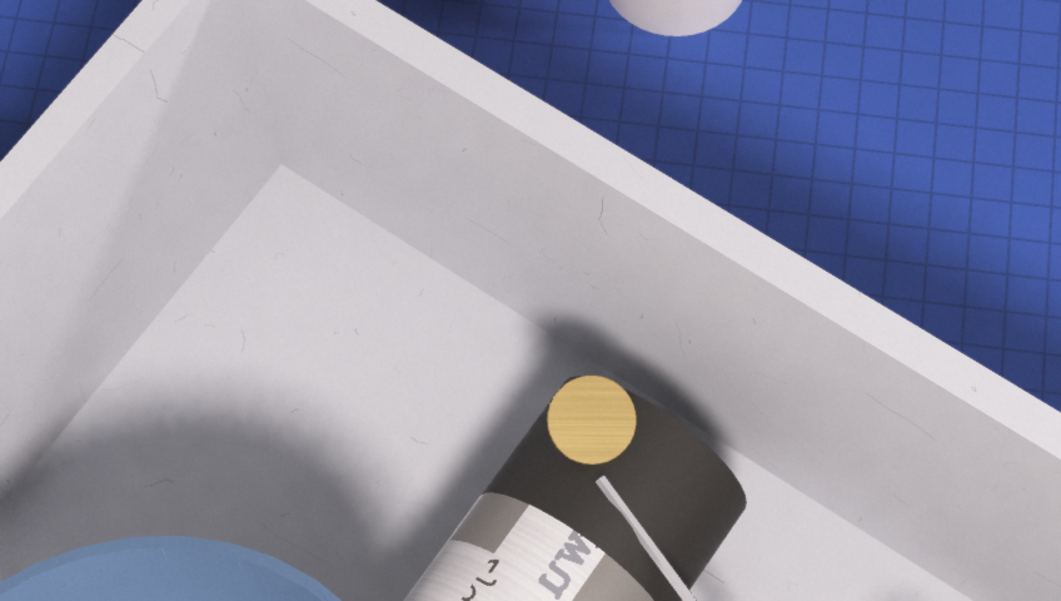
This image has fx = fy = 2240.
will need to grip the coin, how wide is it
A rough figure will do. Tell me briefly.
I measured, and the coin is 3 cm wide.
3 cm

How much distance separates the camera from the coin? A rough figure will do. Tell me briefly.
The depth is 77 cm.

